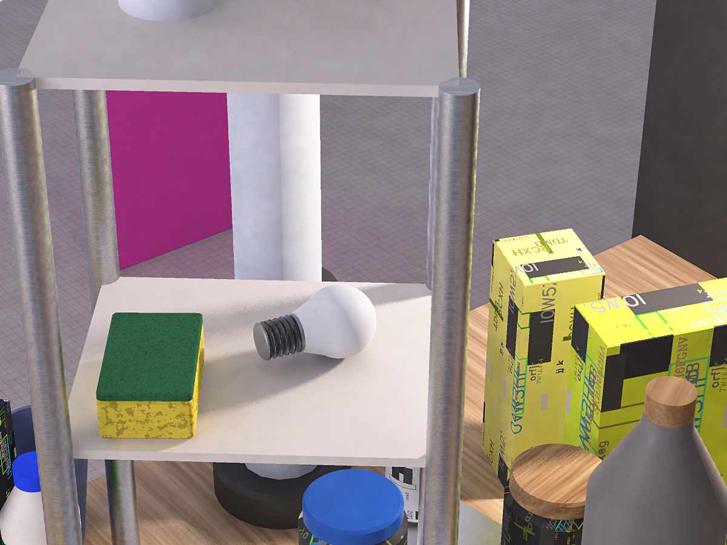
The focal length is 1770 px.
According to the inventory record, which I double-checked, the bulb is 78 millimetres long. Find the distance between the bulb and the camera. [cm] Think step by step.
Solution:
Actual size = 7.8 cm, as given
Edges: (256, 323), (376, 320)
Size in pixels = sqrt((376 - 256)**2 + (323 - 320)**2) = 120 px
Distance from the camera = focal length * actual size / size in pixels = 1770 * 7.8 / 120 = 115.0 cm
